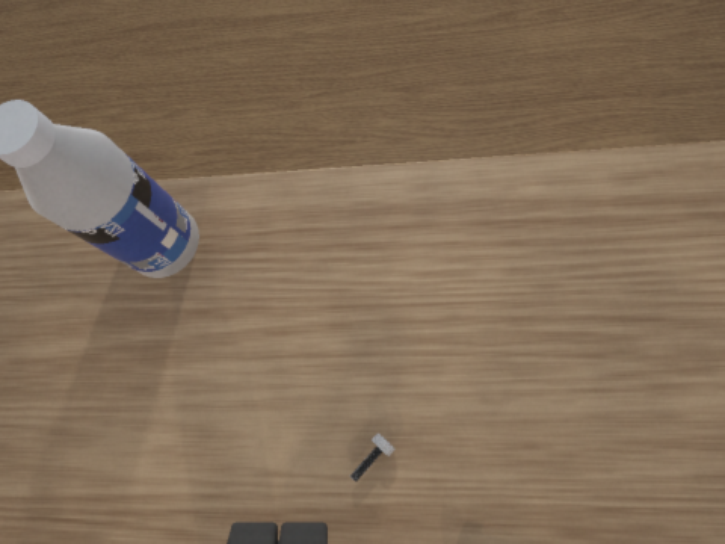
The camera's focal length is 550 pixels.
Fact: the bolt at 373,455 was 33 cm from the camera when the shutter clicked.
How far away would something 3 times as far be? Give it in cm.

99

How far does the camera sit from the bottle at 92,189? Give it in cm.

28.8

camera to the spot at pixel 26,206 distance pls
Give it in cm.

42.9

